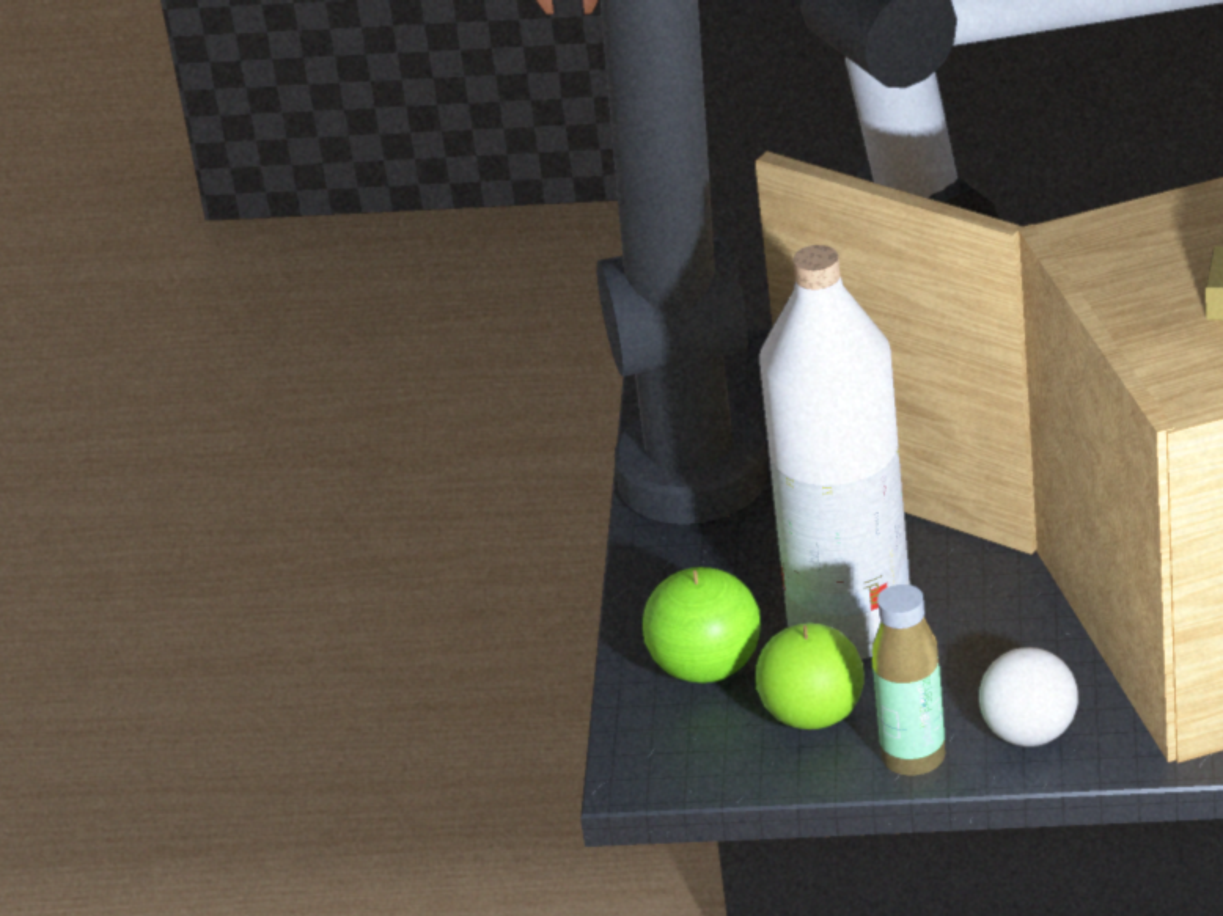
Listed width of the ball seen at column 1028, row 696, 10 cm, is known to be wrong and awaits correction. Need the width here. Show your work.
Depth: about 283.7 cm
Edge pixels: (980, 696), (1076, 696)
Span in the image = 1076 - 980 = 96 px
Focal length: about 4220 px
Actual span = depth * span in the image / focal length = 283.7 * 96 / 4220 = 6.5 cm
